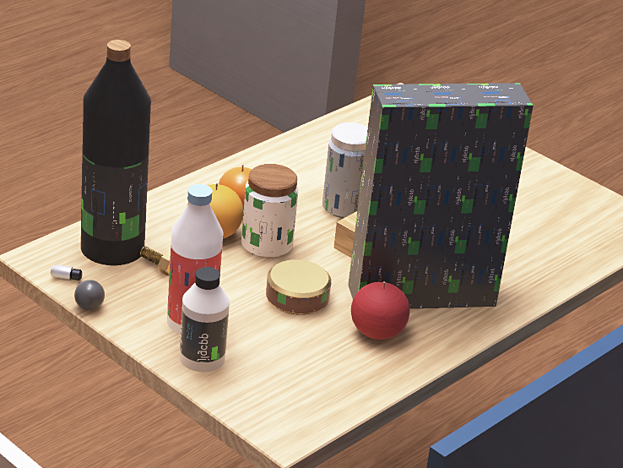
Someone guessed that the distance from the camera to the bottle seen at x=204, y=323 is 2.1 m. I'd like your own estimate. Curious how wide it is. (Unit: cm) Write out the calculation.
Distance ≈ 205.9 cm
Endpoints: (182, 317), (227, 321)
Size in pixels = √((227 − 182)² + (321 − 317)²) = 45 px
Focal length ≈ 1680 px
Real size = distance × size in pixels ÷ focal length = 205.9 × 45 ÷ 1680 = 5.5 cm
